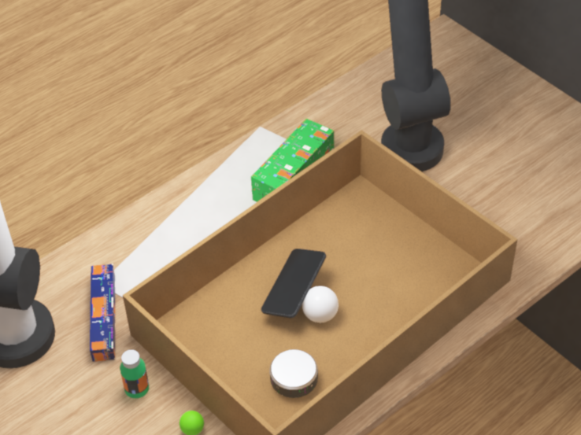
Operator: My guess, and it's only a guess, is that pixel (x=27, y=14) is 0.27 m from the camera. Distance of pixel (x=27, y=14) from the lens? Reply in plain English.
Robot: I'd say 4.2 m.
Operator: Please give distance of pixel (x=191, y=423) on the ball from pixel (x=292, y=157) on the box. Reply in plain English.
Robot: It's about 0.62 m.
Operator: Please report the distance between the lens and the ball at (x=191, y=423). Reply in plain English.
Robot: Maybe 2.07 m.
